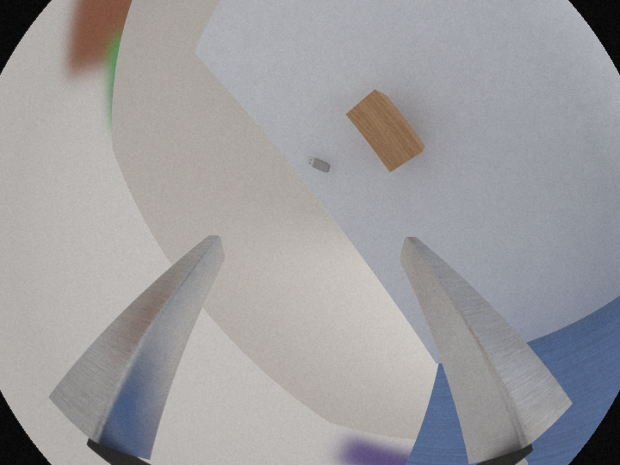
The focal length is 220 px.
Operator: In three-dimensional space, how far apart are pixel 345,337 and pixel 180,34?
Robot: 304.2cm
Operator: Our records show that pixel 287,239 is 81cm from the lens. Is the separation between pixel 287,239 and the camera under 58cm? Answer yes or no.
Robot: no
